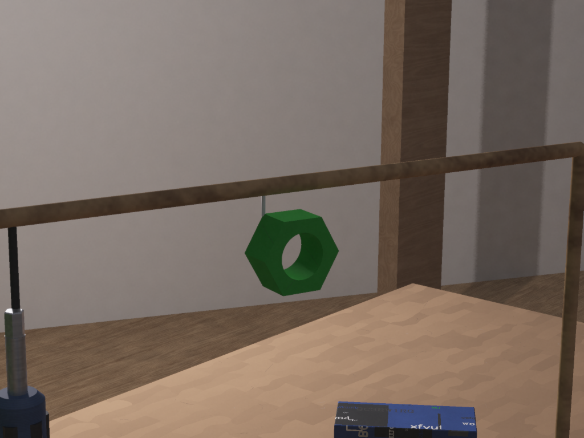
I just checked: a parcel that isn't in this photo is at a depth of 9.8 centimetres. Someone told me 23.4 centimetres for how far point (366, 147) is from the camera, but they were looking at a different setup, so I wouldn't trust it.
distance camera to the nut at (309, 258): 55.3 centimetres
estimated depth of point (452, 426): 117.9 centimetres
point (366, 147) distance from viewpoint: 383.9 centimetres
